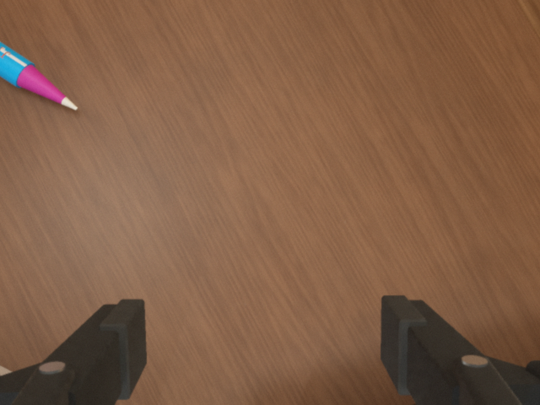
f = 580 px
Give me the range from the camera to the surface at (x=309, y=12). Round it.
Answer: 0.33 m
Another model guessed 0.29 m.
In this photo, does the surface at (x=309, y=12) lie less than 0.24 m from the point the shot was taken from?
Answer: no
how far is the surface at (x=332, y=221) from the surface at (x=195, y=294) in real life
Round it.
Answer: 0.08 m
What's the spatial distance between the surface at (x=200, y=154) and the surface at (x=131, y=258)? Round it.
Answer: 0.06 m
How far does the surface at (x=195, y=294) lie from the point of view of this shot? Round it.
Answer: 0.29 m
